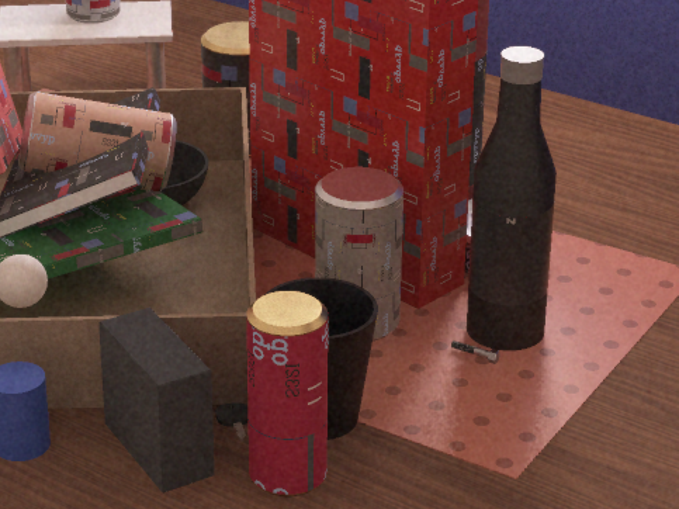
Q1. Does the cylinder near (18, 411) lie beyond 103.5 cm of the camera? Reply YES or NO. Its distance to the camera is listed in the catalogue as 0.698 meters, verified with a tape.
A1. NO

